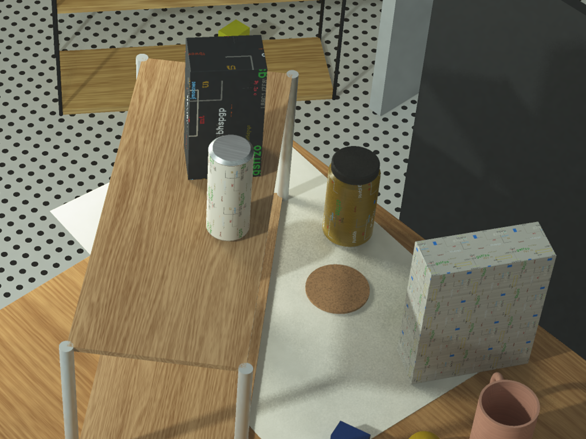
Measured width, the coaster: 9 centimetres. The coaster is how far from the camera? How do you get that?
Real size = 9.0 cm (given)
Opposite edges: (305, 289), (369, 289)
Size in pixels = 369 − 305 = 64 px
Focal length ≈ 1600 px
Depth = focal length × real size ÷ size in pixels = 1600 × 9.0 ÷ 64 = 225.0 cm
